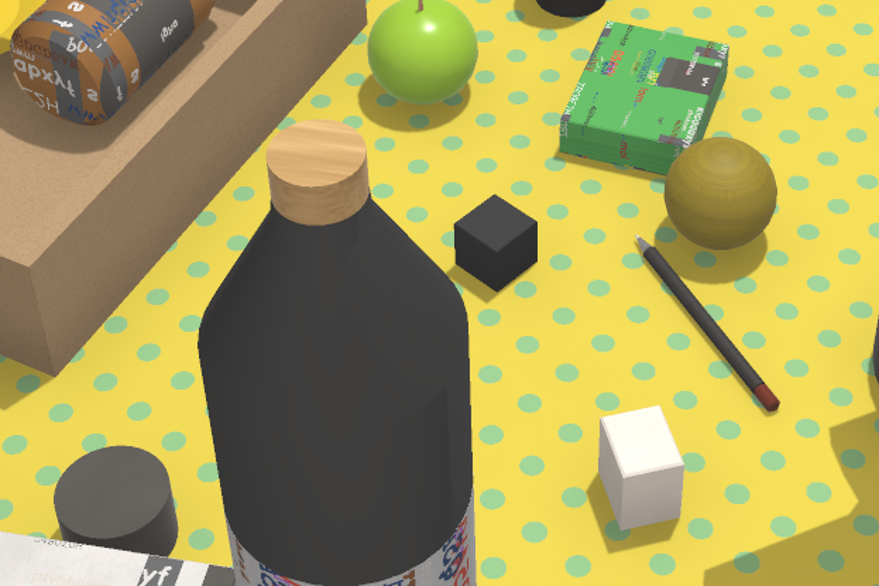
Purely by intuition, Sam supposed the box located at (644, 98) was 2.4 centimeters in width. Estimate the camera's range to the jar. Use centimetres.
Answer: 102.2 centimeters or so.
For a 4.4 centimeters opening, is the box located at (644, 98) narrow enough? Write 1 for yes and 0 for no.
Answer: 0
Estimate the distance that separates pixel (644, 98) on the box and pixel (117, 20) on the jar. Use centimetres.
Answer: It's about 28.4 centimeters.
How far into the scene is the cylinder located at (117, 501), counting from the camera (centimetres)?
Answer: It's 82.1 centimeters away.
